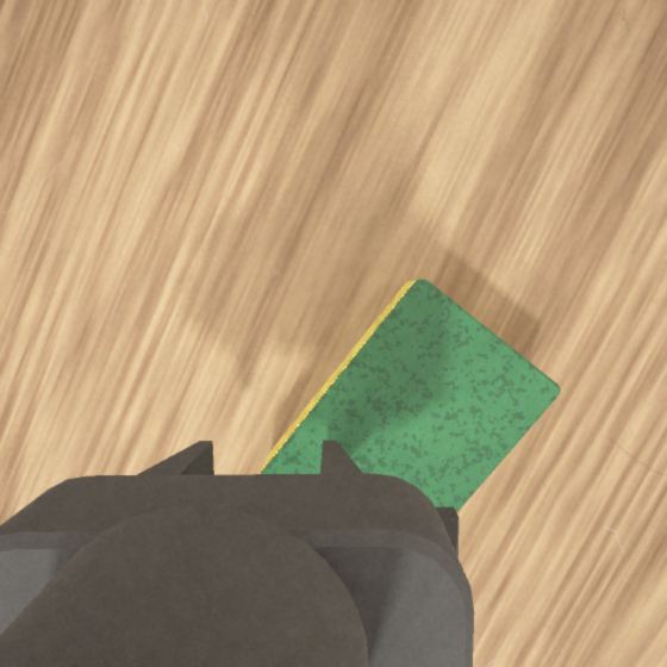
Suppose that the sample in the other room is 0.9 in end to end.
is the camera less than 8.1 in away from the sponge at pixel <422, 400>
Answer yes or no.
Yes
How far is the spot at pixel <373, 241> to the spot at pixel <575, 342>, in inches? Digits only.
3.8
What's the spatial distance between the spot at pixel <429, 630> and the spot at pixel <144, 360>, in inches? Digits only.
6.6
